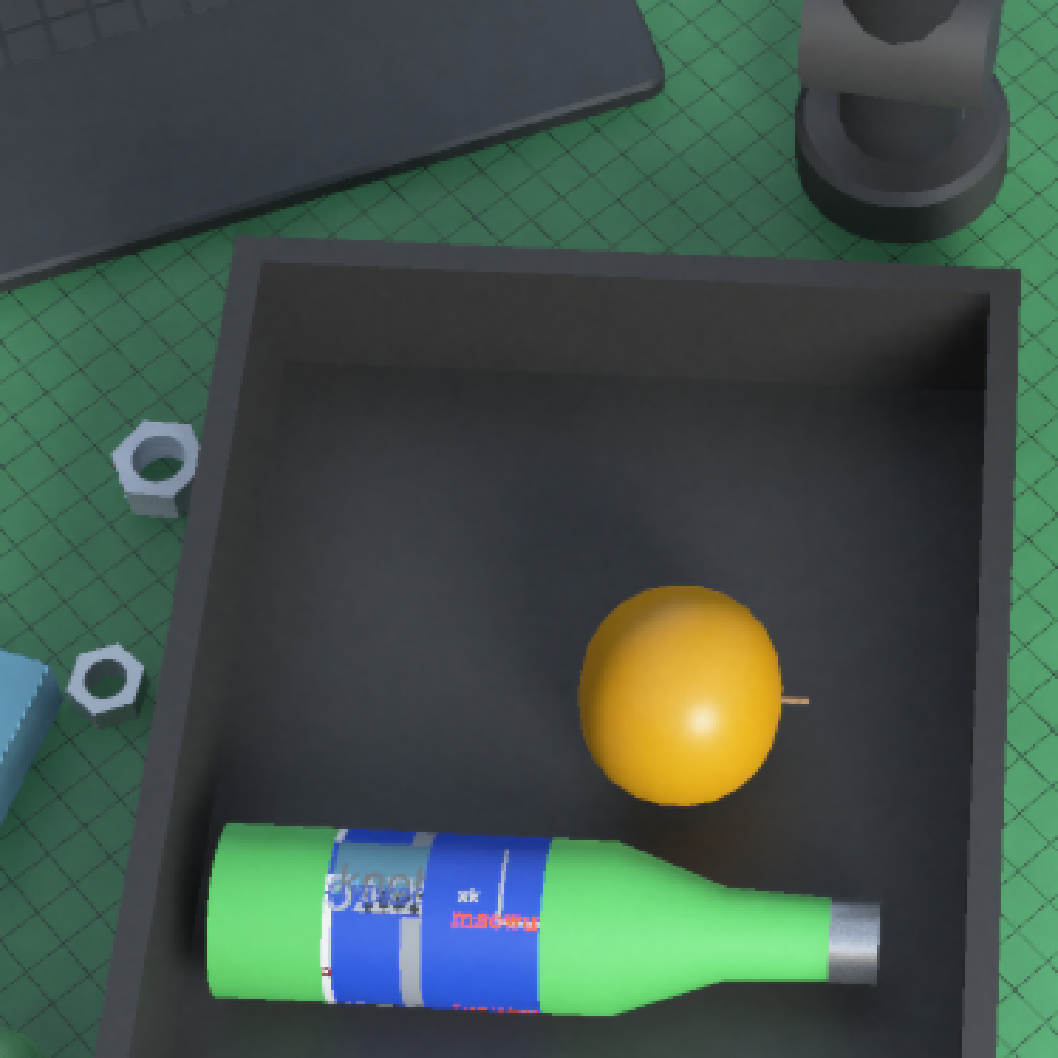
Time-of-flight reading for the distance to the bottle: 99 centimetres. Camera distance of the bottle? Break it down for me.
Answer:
Distance = 99.0 cm (from the question)
So the depth is 99.0 cm.
